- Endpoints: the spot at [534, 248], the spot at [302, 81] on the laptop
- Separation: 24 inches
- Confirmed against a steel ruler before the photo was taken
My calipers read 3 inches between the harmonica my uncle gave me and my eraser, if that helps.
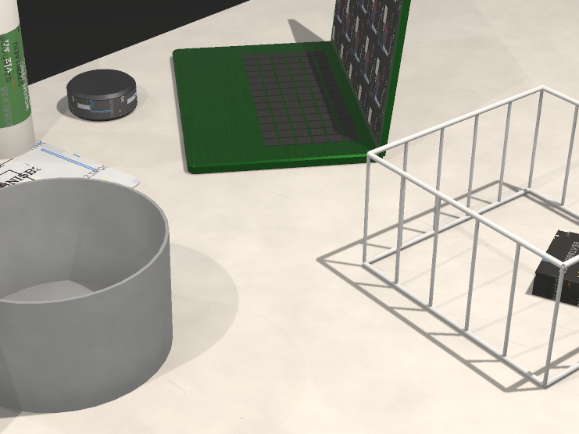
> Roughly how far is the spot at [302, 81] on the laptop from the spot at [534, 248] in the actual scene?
24 inches
